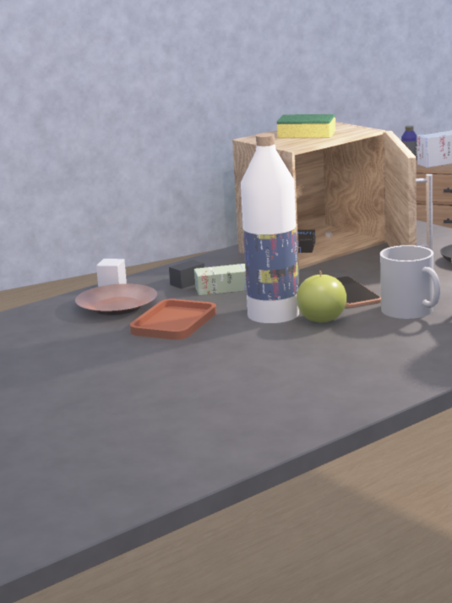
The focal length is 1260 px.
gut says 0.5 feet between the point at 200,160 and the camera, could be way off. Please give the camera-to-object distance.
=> Measured from the camera, the point at 200,160 is 17 feet away.
